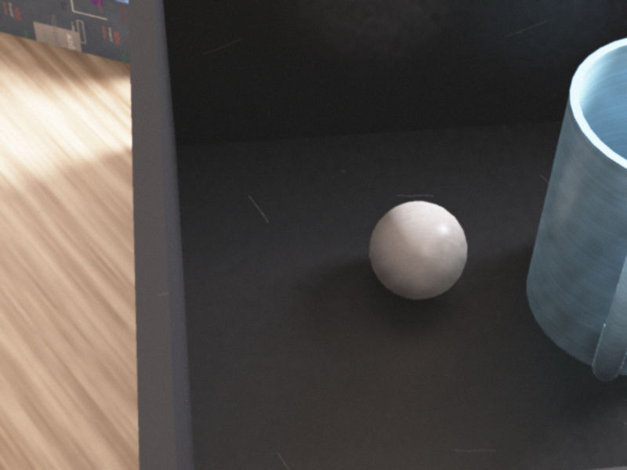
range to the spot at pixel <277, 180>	555 mm
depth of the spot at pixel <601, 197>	430 mm
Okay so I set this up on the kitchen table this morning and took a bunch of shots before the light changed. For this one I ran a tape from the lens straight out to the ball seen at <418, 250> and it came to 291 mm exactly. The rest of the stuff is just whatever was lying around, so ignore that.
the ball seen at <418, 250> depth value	291 mm
